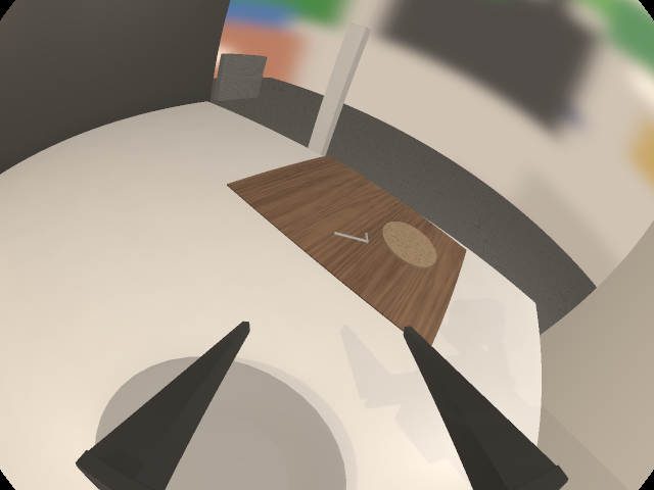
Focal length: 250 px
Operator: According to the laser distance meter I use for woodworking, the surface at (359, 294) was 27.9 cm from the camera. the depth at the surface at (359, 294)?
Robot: 27.9 cm.
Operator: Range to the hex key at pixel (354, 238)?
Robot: 34.5 cm.
